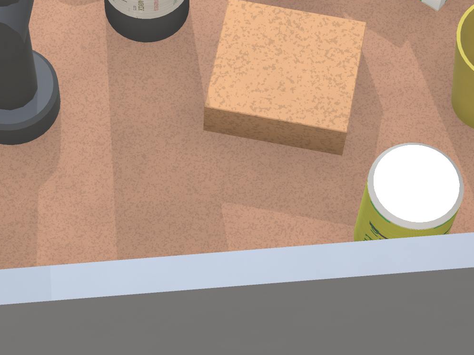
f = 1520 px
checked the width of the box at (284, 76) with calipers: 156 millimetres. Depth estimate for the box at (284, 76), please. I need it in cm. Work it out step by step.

Actual size: about 15.6 cm (from the question)
Edge pixels: (214, 63), (354, 89)
Apparent size = sqrt((354 - 214)^2 + (89 - 63)^2) = 142 px
Depth = focal length * actual size / apparent size = 1520 * 15.6 / 142 = 167.0 cm
